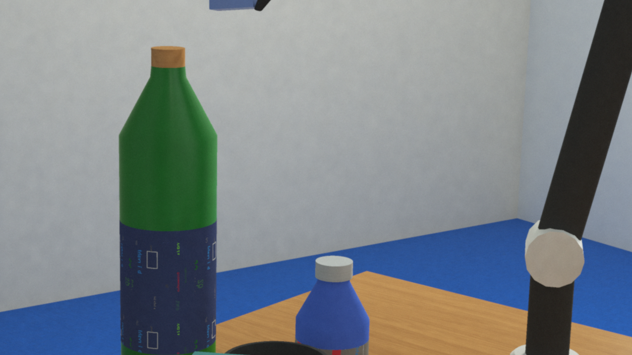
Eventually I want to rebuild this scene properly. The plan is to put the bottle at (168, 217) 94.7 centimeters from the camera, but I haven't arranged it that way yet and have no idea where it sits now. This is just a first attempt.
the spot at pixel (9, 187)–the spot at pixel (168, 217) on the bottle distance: 304.1 centimeters
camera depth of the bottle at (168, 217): 105.2 centimeters
